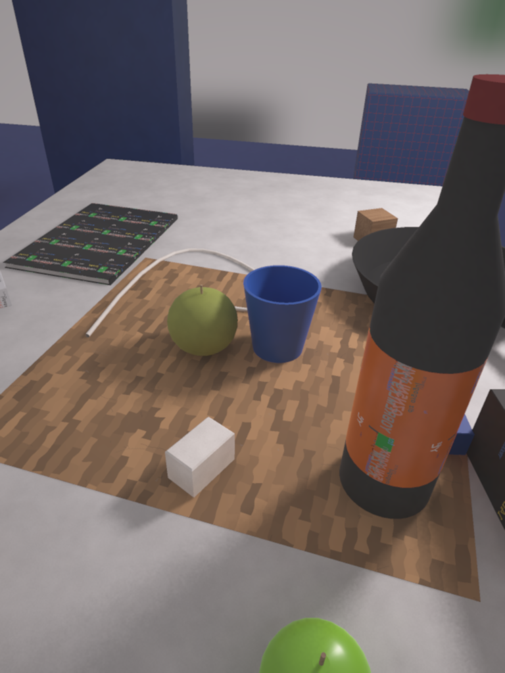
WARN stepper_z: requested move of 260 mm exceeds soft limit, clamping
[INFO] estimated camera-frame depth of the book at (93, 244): 728 mm
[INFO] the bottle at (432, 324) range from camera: 266 mm
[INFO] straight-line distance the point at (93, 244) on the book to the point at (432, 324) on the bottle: 592 mm
